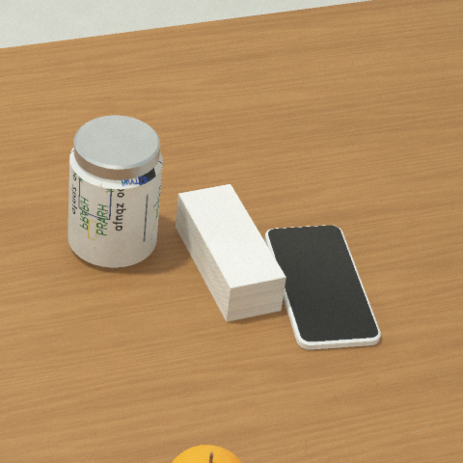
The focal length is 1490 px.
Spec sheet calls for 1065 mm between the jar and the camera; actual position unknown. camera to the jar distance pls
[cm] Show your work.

True span ≈ 7.4 cm
Endpoints: (68, 190), (159, 193)
Span in pixels = sqrt((159 - 68)^2 + (193 - 190)^2) = 91 px
Depth = focal length * true span / span in pixels = 1490 * 7.4 / 91 = 121.2 cm
